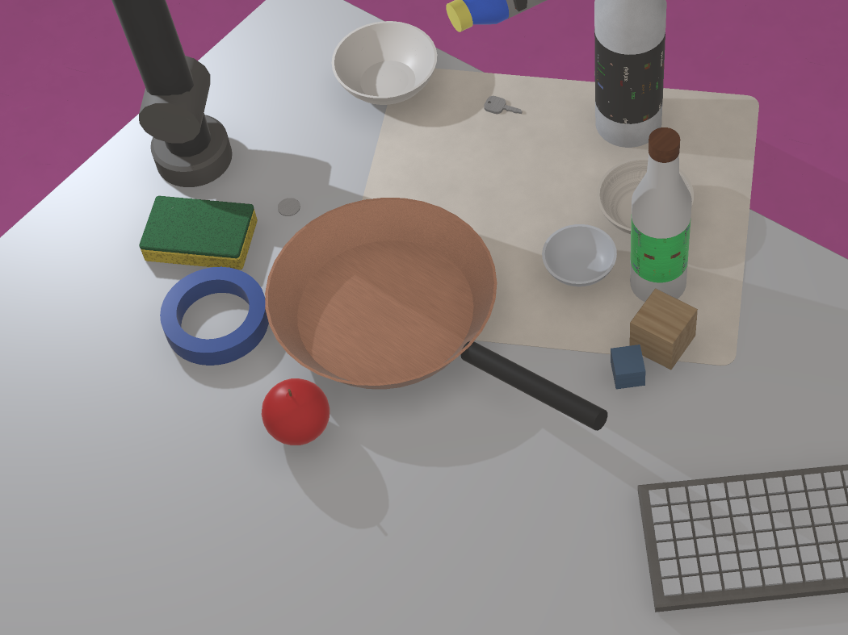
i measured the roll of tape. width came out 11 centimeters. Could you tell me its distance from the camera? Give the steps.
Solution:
True span = 11.0 cm (your figure)
Edges: (164, 333), (264, 299)
Span in the image = √((264 − 164)² + (333 − 299)²) = 106 px
Focal length ≈ 1630 px
Depth = focal length × true span ÷ span in the image = 1630 × 11.0 ÷ 106 = 169.2 cm
